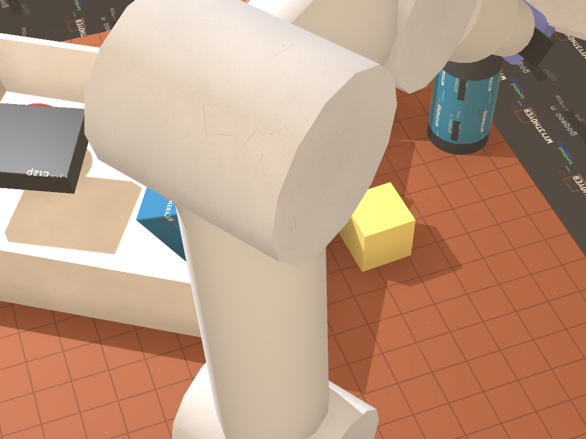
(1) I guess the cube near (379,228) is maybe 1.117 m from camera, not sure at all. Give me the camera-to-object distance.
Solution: About 0.943 m.
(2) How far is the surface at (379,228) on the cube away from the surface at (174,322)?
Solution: About 0.194 m.
